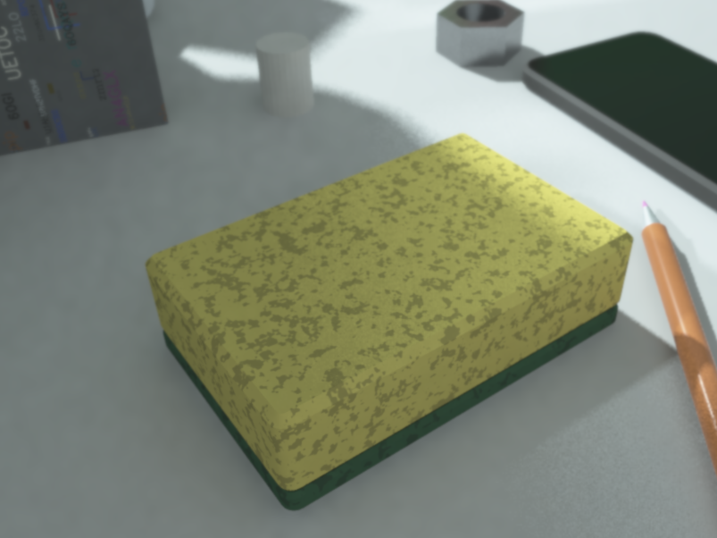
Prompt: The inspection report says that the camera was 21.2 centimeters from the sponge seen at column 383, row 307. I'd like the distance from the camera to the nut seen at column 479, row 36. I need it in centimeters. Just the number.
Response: 39.8

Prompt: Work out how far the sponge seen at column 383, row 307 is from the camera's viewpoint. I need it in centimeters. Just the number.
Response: 21.2

